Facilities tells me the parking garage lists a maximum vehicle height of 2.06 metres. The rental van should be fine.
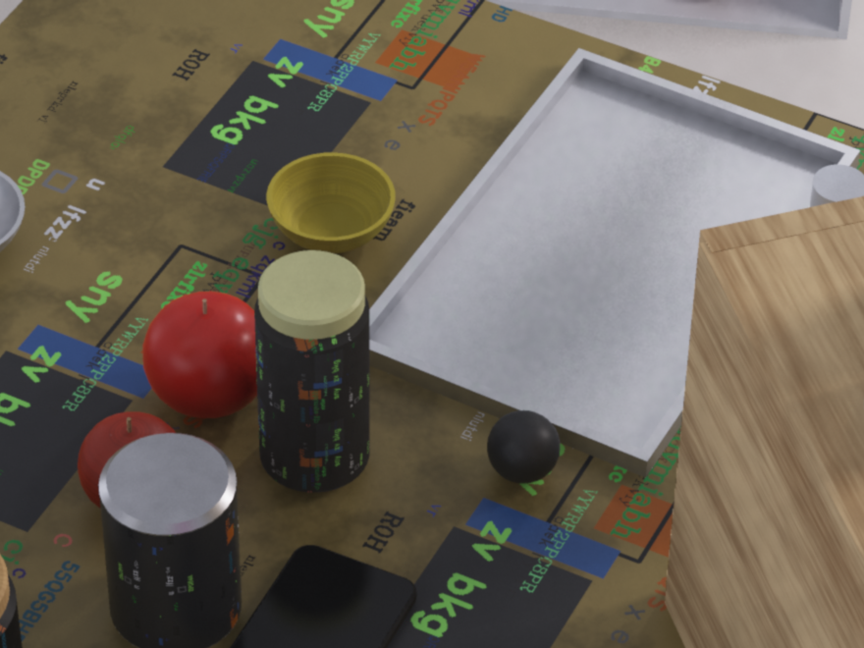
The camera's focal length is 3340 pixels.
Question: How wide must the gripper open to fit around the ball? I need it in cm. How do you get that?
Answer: Distance ~ 193.3 cm
Edges: (497, 421), (549, 472)
Apparent size = sqrt((549 - 497)**2 + (472 - 421)**2) = 73 px
True size = distance * apparent size / focal length = 193.3 * 73 / 3340 = 4.2 cm
